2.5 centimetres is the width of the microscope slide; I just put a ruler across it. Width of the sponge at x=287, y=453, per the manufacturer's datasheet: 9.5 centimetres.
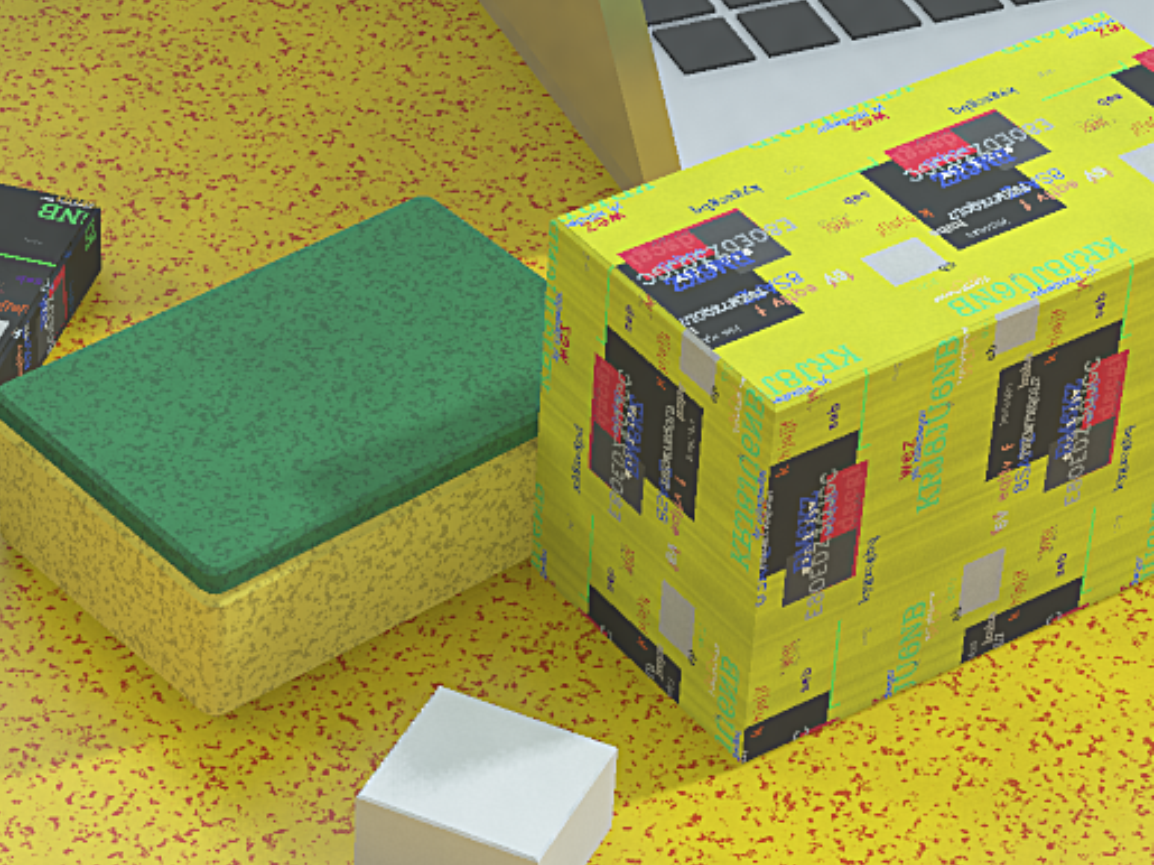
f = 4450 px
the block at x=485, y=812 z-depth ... 71.5 centimetres.
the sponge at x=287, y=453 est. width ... 9.5 centimetres.
